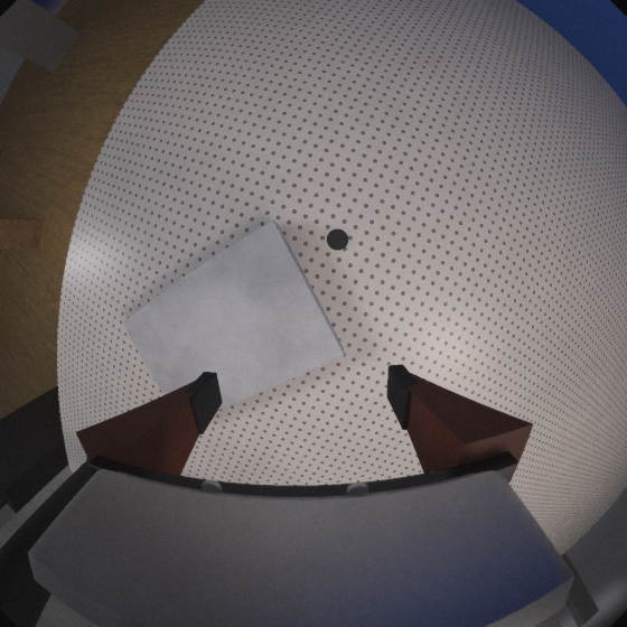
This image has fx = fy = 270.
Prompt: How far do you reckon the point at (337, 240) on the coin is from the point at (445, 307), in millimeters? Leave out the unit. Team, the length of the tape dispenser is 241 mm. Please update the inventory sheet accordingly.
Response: 118

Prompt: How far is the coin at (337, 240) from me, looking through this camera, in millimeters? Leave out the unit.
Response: 223

